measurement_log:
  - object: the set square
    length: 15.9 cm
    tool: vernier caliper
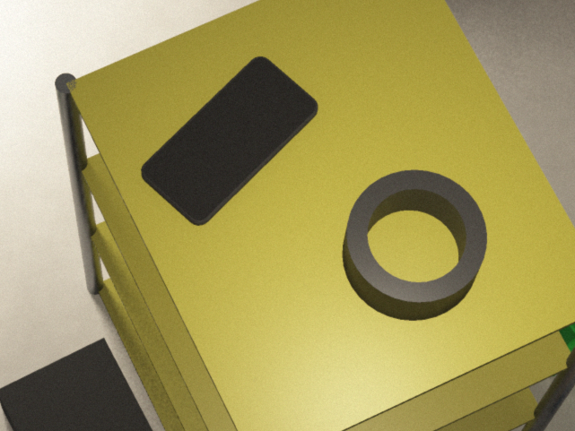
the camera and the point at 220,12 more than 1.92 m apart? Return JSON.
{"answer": true}

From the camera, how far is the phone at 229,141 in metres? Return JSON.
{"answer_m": 1.62}

